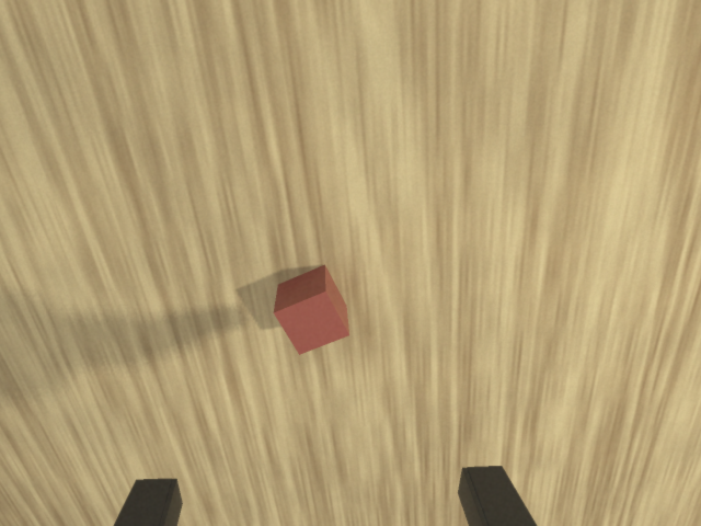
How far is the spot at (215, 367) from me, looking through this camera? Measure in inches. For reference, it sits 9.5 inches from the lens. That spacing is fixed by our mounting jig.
9.5 inches

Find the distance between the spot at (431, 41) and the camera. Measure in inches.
7 inches

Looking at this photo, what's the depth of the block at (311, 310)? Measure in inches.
7.8 inches

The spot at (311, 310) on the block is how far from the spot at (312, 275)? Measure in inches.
0.8 inches

